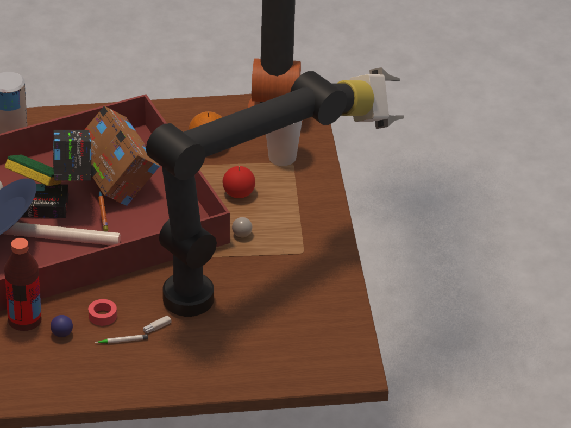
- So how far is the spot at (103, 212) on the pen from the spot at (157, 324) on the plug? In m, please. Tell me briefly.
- I get 0.3 m.
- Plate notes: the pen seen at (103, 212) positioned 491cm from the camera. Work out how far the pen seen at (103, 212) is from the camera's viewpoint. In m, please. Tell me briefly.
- I'll go with the given 4.91 m.
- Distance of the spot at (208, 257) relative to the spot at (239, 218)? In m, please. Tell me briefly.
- I get 0.23 m.
